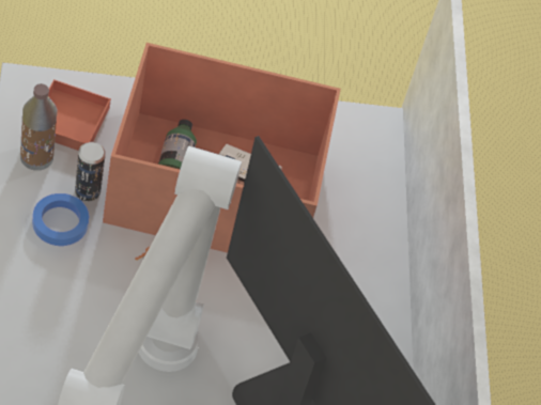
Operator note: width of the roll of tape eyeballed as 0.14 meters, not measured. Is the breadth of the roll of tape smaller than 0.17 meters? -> yes
